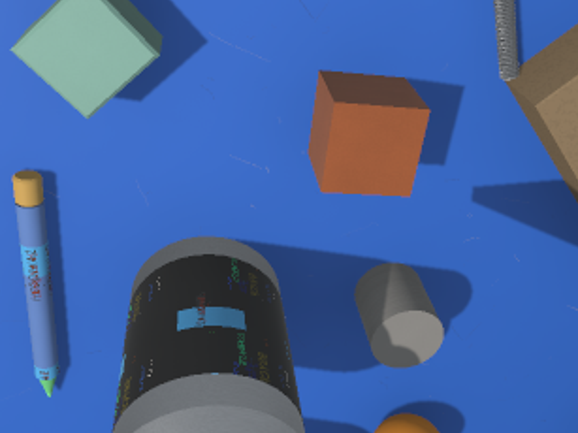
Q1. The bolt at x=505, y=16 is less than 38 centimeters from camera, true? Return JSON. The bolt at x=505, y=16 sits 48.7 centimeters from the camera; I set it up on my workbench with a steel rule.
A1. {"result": false}

